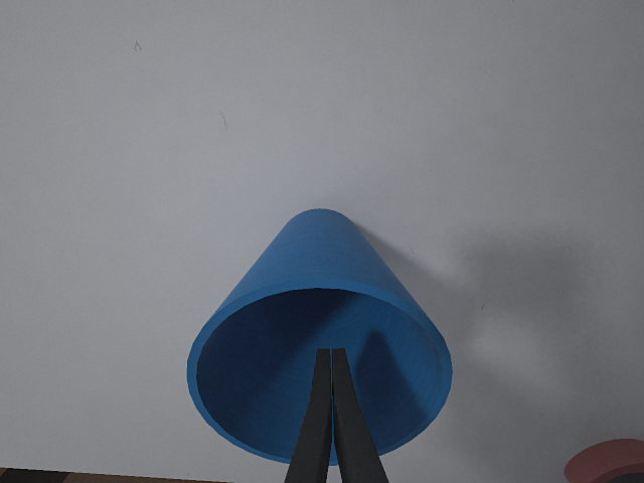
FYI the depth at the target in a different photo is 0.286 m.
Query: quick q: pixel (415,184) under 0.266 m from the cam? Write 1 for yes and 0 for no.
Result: 1
